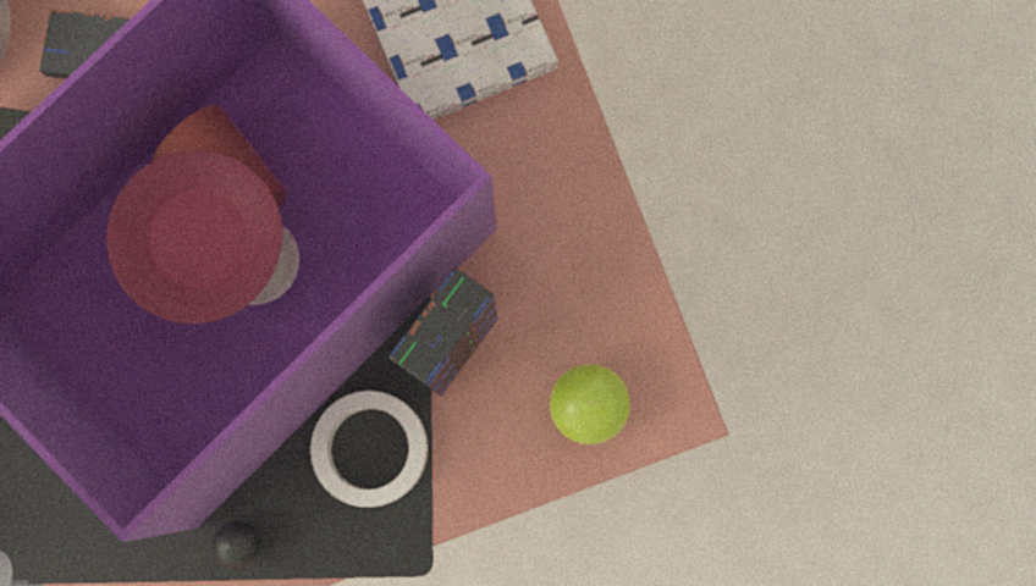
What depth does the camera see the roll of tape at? It's about 1152 mm away.
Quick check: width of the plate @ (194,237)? My estimate is 152 mm.
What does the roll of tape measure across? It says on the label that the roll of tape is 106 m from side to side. I think there's been a mix-up: it looks like 106 mm, not 106 m.
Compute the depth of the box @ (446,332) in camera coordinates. Depth: 1009 mm.
